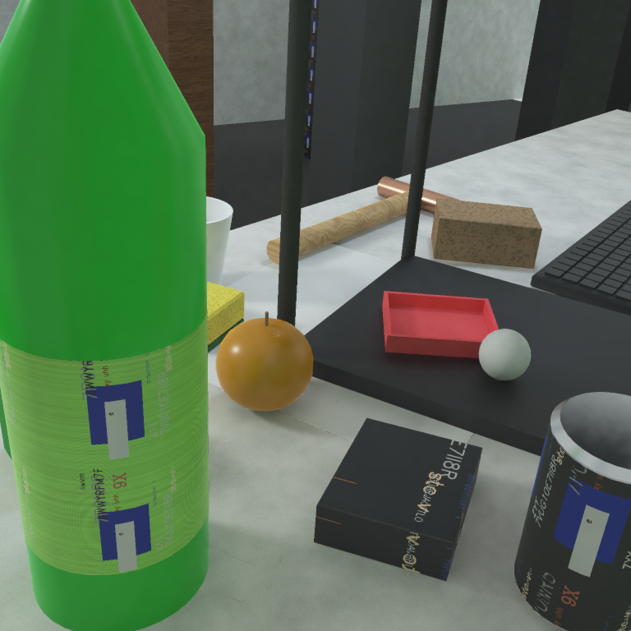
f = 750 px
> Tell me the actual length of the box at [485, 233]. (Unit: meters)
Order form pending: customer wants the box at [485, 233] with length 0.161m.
0.116
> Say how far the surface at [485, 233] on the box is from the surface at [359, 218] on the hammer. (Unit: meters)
0.144
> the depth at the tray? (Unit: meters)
0.646
